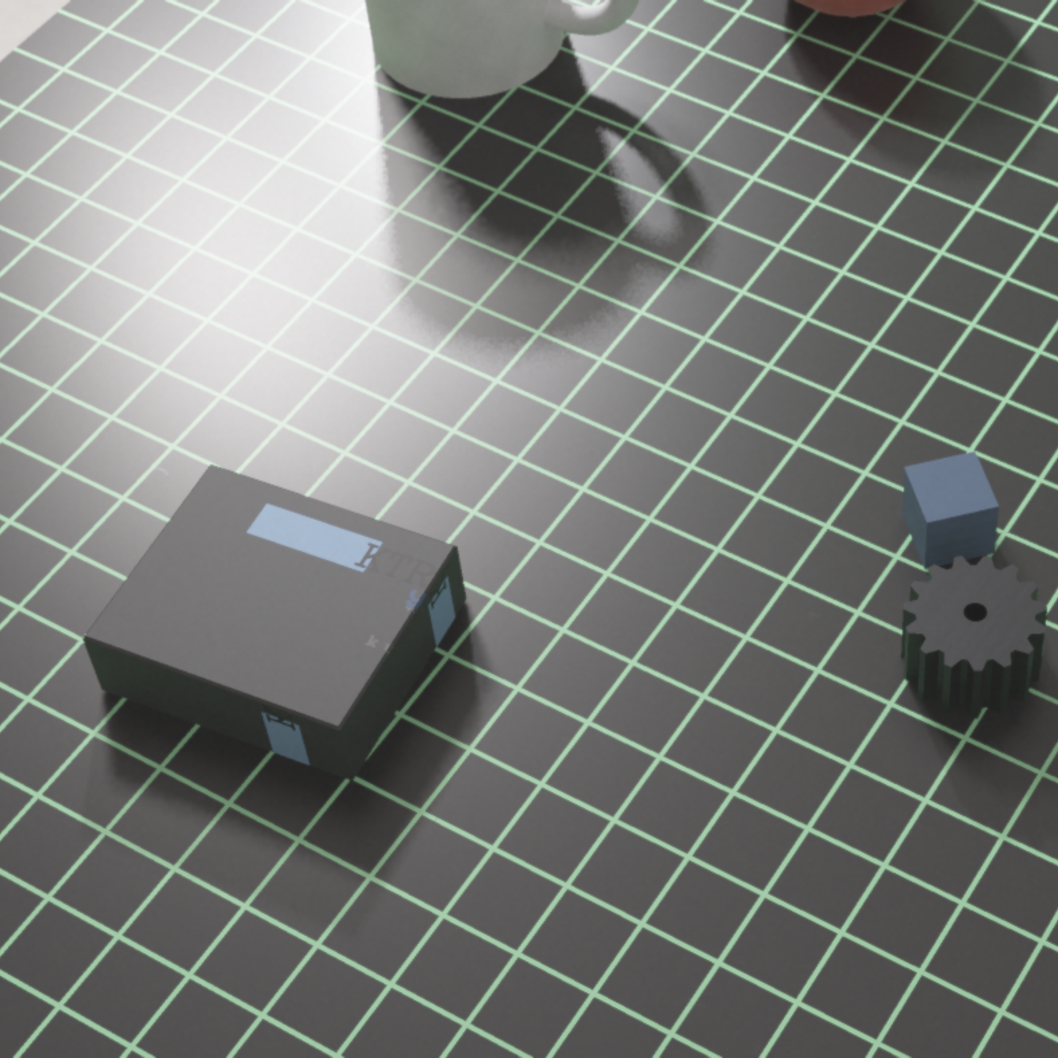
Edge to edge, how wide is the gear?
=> about 4 centimeters
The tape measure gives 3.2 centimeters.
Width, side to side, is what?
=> 3.2 centimeters
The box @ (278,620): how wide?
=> about 6.9 centimeters
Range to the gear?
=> about 57.4 centimeters
